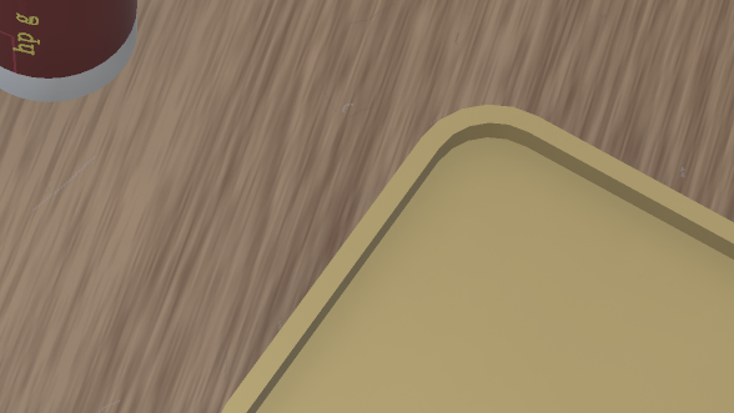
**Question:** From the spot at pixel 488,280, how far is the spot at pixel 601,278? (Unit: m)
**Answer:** 0.04

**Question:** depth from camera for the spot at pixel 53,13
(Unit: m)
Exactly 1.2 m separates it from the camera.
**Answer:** 1.2

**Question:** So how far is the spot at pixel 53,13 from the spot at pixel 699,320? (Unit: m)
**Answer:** 0.24

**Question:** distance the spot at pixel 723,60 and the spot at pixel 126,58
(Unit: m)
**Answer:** 0.21

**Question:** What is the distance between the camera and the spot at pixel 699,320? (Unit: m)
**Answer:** 1.21

